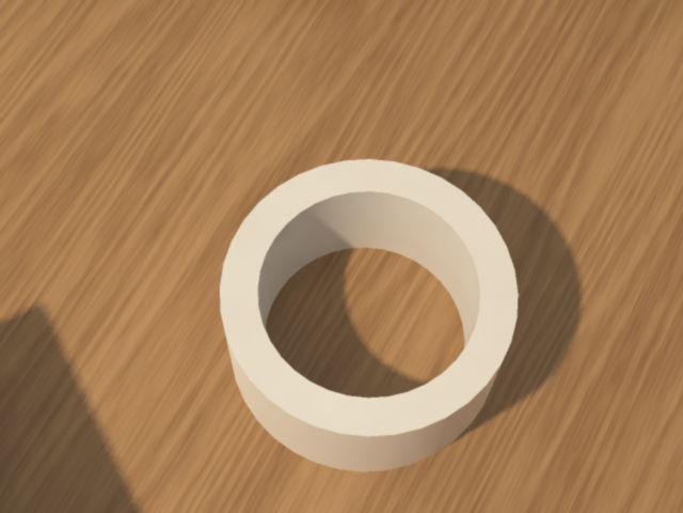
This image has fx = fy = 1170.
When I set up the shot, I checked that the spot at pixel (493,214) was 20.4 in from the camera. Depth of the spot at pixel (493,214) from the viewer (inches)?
20.4
